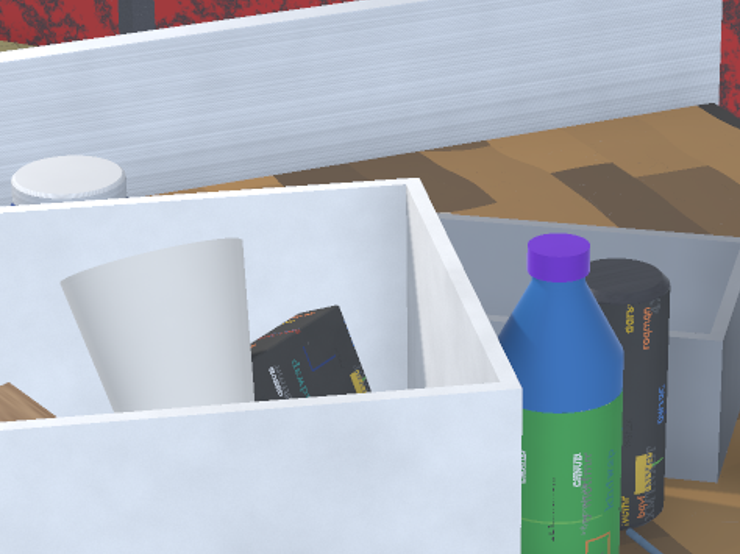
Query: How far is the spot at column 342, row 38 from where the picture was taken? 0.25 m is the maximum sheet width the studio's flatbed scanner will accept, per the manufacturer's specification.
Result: 2.03 m
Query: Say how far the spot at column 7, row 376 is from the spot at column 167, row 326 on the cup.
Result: 0.19 m
